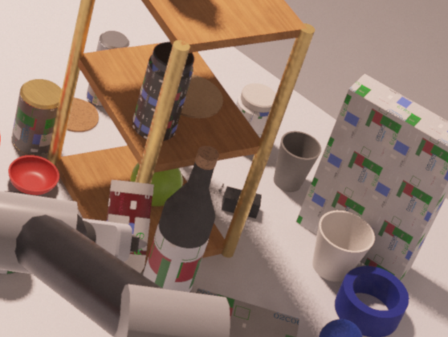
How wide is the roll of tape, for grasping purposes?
0.1 m
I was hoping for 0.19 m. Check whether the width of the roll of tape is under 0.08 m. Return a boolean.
false
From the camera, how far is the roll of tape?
2.09 m
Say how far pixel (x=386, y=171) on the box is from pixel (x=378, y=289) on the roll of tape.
0.19 m
